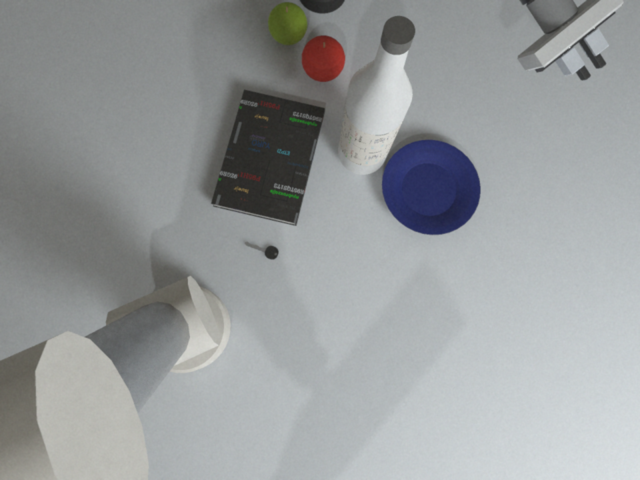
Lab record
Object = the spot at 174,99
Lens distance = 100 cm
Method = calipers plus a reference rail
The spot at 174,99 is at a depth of 100 cm.
